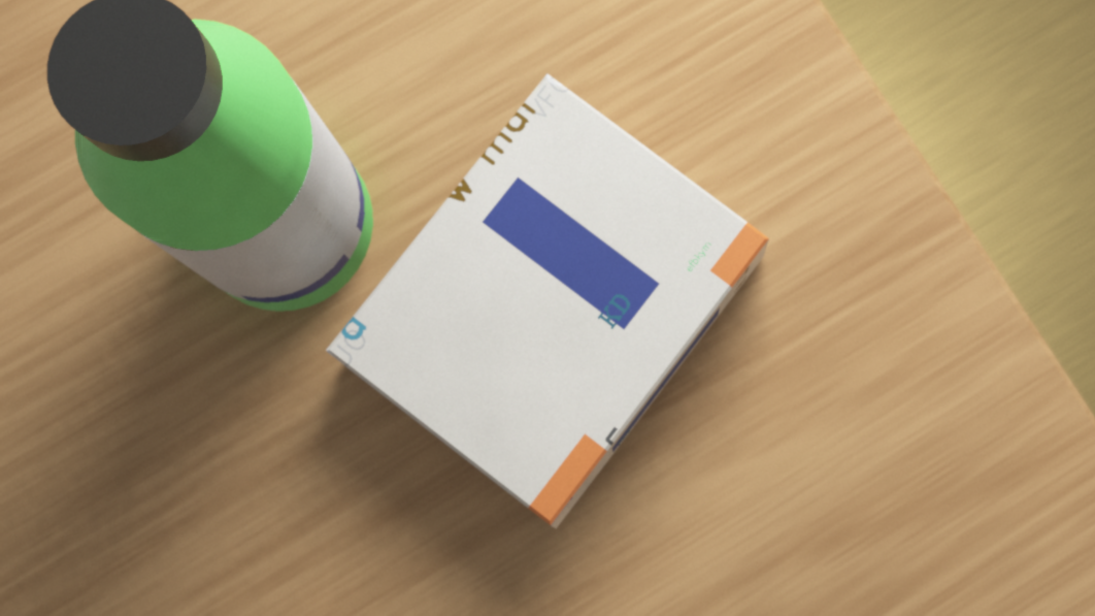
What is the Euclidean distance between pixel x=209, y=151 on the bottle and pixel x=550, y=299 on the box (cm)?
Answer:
My estimate is 11.7 cm.
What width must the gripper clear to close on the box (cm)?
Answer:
7.2 cm, roughly.
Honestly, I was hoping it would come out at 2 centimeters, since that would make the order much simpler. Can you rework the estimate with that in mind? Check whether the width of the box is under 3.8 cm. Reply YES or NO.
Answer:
NO
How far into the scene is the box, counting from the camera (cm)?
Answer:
That's 45.5 cm.
